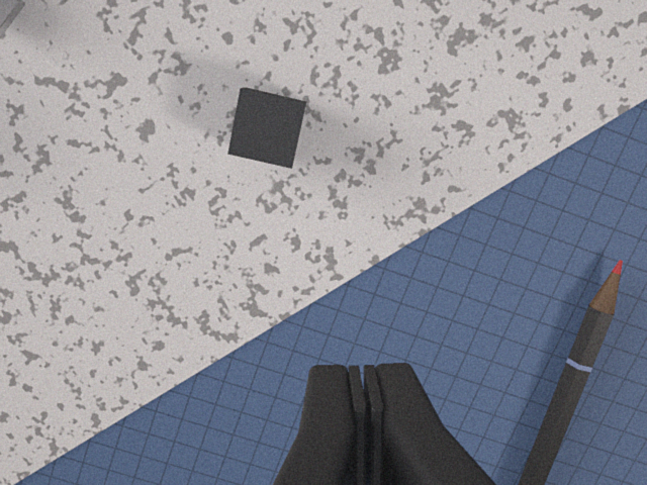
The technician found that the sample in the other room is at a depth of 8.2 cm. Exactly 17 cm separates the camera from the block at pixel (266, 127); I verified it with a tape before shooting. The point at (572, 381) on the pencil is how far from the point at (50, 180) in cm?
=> 18.8
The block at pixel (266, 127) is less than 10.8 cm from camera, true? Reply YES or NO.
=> NO.
